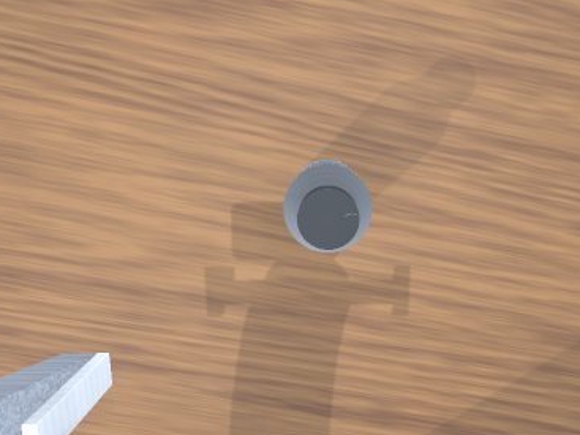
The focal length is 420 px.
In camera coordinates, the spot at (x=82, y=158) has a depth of 0.31 m.
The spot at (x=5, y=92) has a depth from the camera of 0.3 m.
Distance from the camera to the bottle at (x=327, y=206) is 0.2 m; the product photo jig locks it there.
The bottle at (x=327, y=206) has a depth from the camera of 0.2 m.
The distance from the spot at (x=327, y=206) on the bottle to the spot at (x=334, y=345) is 0.16 m.
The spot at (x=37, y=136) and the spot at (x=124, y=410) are 0.21 m apart.
